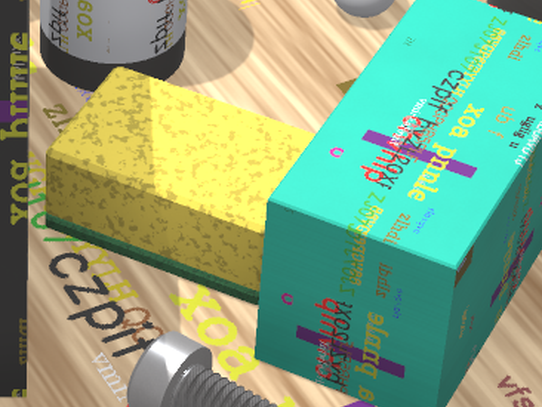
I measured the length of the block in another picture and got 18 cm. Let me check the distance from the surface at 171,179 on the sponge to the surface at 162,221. 1.5 cm
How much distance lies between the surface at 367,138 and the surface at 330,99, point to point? 13.2 cm
